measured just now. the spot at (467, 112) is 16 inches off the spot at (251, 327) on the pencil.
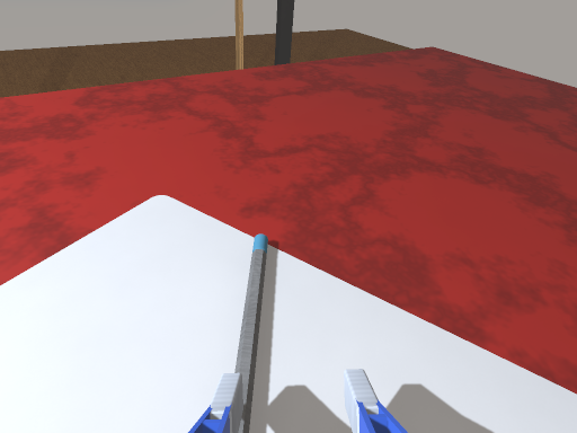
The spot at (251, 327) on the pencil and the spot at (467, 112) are 16 inches apart.
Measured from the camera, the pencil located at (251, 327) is 6.3 inches away.
